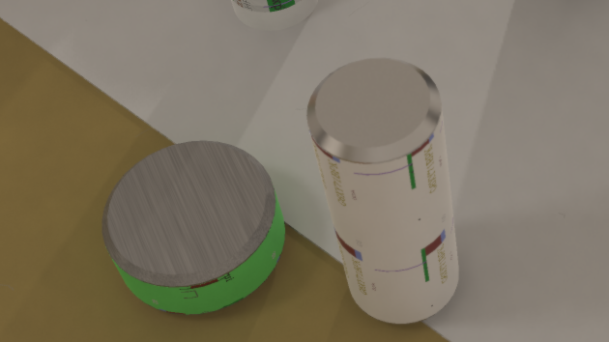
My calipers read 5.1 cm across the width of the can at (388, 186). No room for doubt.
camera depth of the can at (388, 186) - 46.3 cm
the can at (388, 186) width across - 5.1 cm
